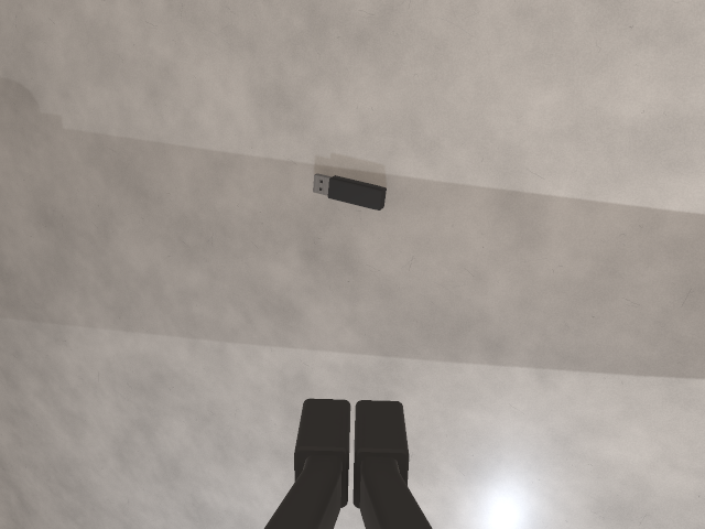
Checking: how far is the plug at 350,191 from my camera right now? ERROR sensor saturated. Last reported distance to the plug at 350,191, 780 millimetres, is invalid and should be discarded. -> 369 millimetres
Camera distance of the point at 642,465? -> 364 millimetres
